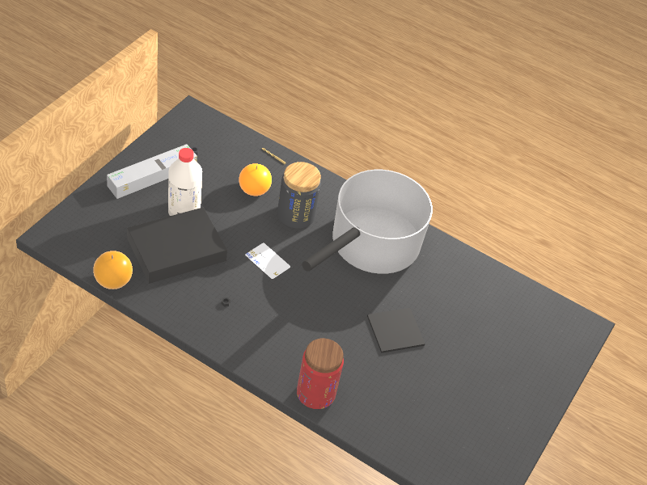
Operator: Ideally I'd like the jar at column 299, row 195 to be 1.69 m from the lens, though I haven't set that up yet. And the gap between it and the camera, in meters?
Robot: About 2.21 m.
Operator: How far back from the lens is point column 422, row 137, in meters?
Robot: About 3.55 m.
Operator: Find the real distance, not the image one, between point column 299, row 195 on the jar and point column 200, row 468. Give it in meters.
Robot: About 0.84 m.
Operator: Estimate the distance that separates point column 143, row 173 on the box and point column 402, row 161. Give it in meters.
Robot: About 1.35 m.
